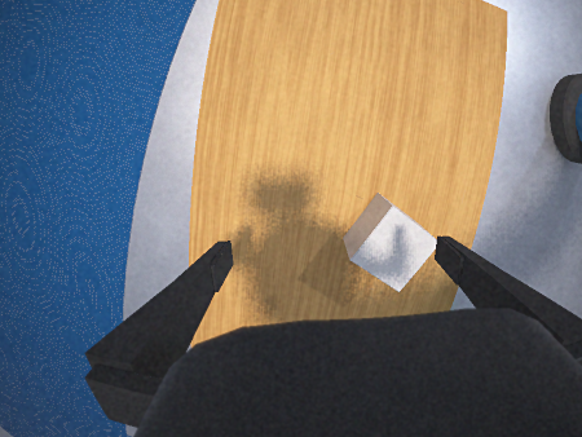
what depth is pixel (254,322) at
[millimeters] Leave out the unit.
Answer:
269
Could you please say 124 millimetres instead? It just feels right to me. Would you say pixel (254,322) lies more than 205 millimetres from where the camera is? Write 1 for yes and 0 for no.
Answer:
1
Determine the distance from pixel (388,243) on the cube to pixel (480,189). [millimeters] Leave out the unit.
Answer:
108
